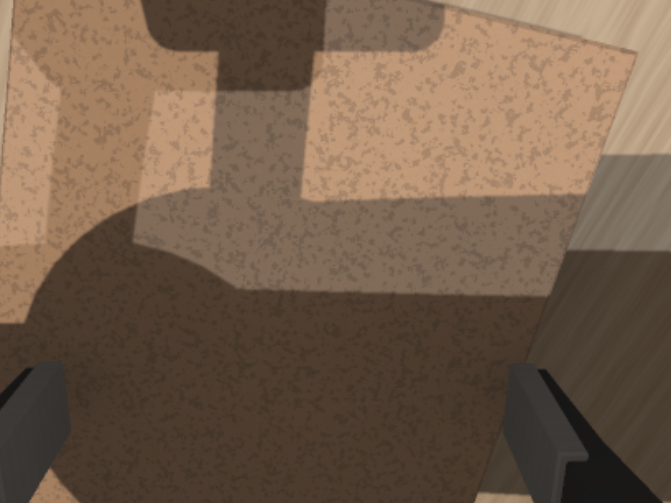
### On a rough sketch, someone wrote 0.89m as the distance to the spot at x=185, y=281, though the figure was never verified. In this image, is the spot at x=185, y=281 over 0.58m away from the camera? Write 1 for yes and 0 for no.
0

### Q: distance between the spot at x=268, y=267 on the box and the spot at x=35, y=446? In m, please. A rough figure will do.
0.05m

